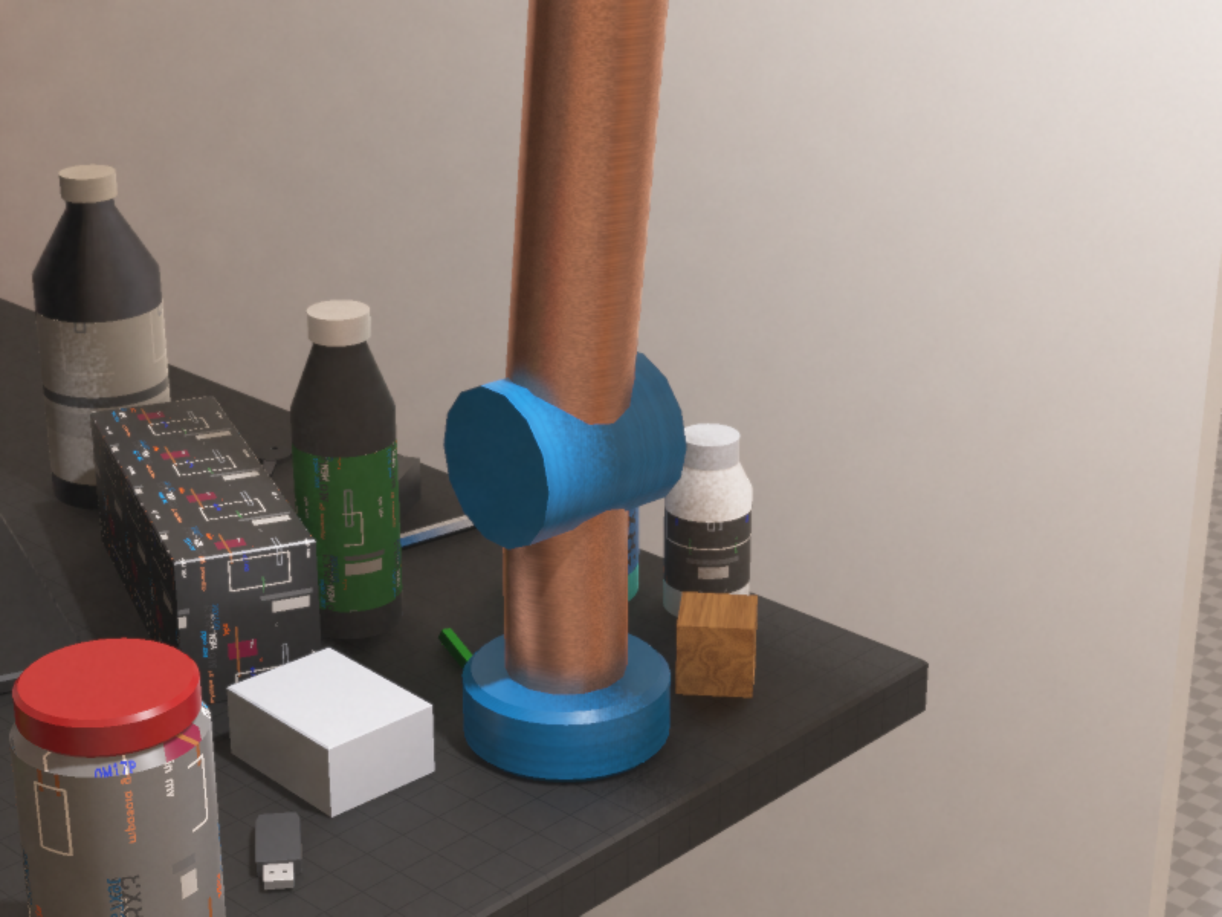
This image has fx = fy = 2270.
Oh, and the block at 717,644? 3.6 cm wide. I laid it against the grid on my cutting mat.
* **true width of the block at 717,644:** 3.6 cm.
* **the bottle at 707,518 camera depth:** 110.9 cm.
